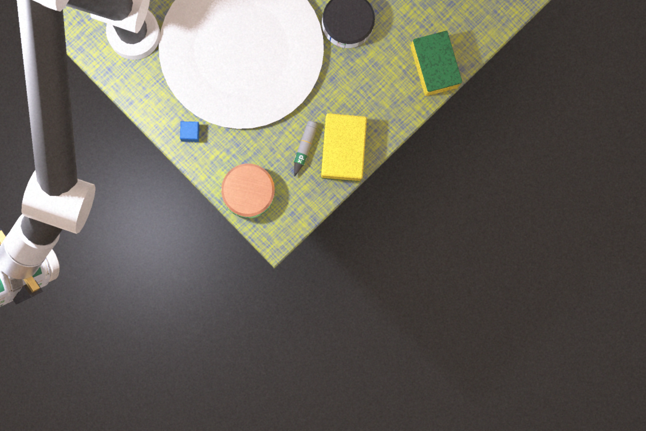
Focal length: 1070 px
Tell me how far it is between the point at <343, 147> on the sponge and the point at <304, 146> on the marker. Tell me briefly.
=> About 0.2 feet, straight-line.
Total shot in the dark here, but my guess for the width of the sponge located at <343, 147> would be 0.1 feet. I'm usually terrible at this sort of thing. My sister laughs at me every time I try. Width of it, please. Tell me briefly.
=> Close to 0.2 feet.
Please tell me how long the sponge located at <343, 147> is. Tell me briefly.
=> Roughly 0.3 feet.
